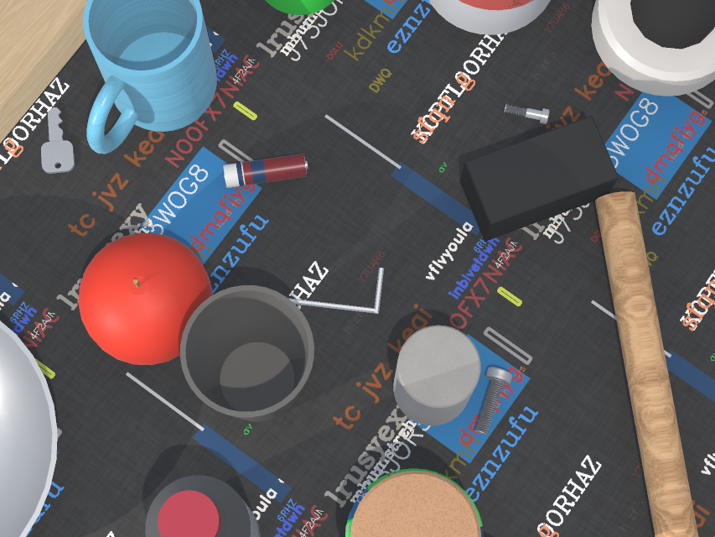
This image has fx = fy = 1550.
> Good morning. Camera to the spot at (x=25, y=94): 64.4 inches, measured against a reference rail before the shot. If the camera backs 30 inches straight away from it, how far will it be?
94.4 inches
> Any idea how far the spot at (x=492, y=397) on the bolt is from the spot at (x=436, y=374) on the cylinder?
about 2.7 inches
